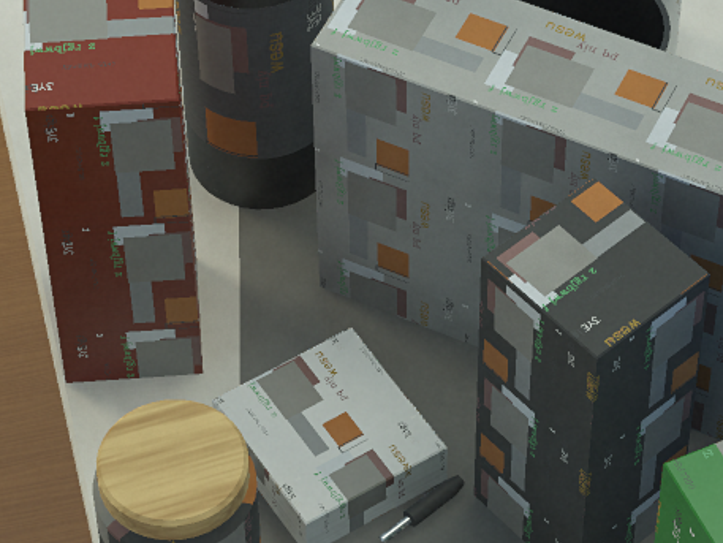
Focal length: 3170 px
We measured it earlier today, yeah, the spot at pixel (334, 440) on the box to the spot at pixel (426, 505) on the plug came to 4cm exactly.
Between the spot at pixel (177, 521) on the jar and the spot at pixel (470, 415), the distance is 16cm.
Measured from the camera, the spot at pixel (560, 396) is 104cm away.
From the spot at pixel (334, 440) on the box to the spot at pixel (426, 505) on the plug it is 4cm.
